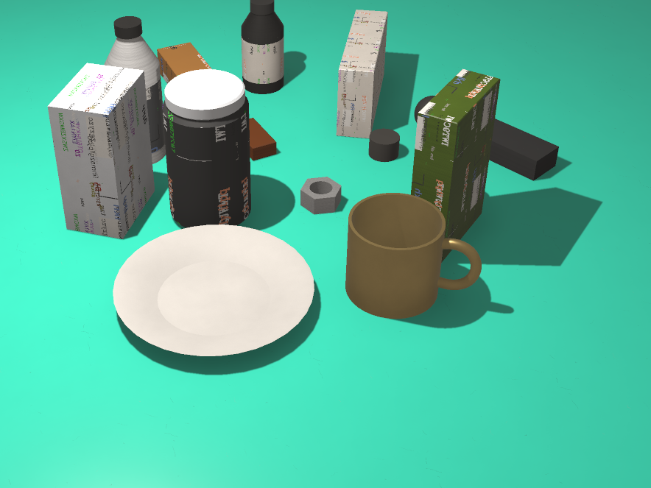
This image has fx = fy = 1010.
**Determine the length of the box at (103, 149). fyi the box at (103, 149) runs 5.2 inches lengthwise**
5.2 inches

